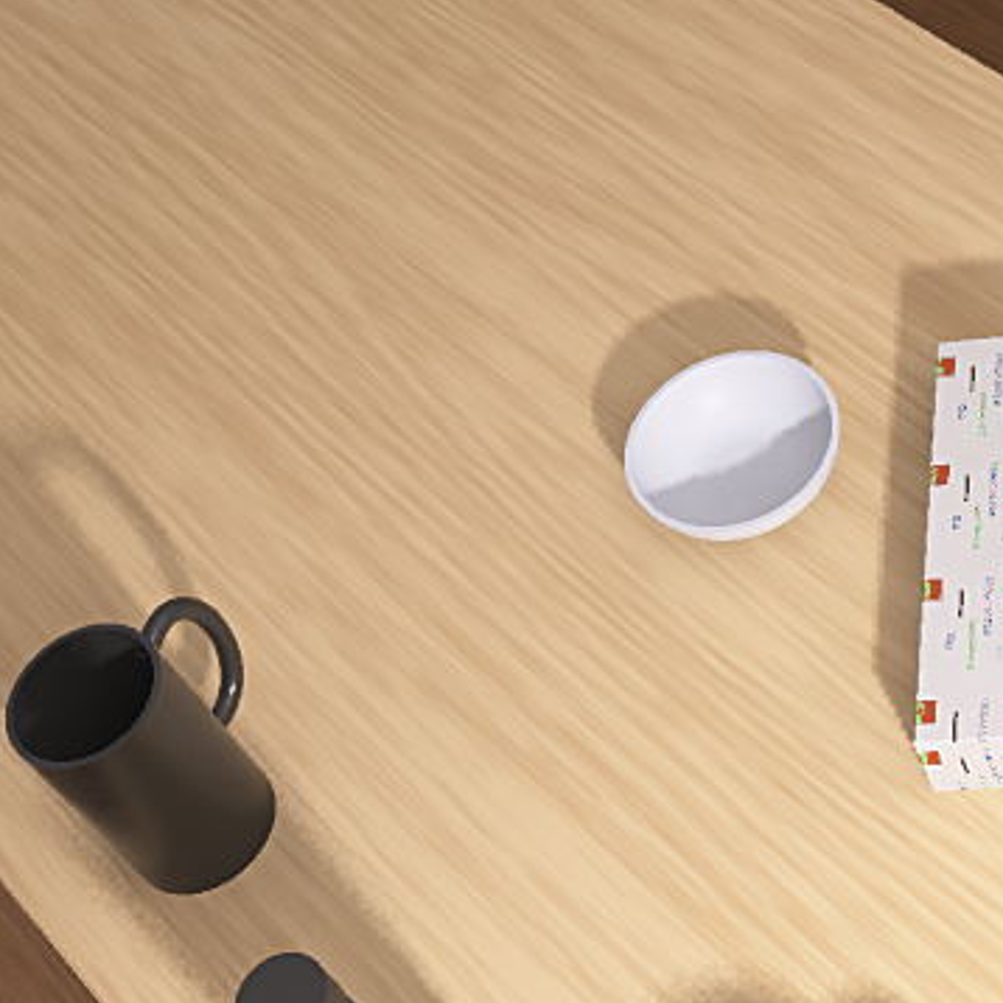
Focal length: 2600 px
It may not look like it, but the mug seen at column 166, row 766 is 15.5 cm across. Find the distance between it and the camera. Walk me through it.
Real size = 15.5 cm (your figure)
Edge pixels: (69, 634), (269, 834)
Apparent size = √((269 − 69)² + (834 − 634)²) = 283 px
Distance = focal length × real size / apparent size = 2600 × 15.5 / 283 = 142.4 cm
